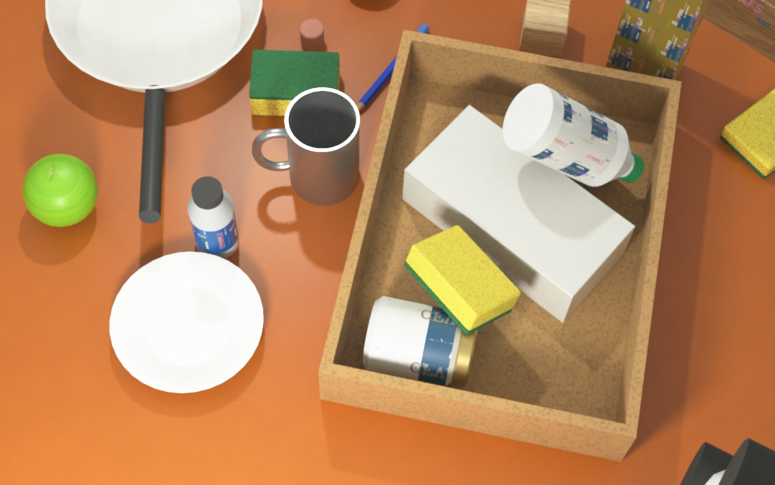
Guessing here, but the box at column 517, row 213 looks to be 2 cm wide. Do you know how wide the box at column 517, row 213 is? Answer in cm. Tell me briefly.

In reality, the box at column 517, row 213 is 11 cm wide.

